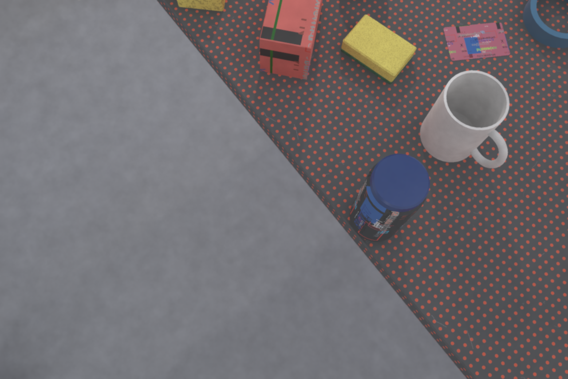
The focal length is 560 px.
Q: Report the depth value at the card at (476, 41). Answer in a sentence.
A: That's 79.8 centimetres.
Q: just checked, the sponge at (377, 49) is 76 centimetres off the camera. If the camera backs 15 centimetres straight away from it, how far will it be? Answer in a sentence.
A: It works out to 91 centimetres.
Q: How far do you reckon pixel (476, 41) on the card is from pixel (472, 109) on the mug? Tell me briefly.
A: Straight line: 12.6 centimetres.
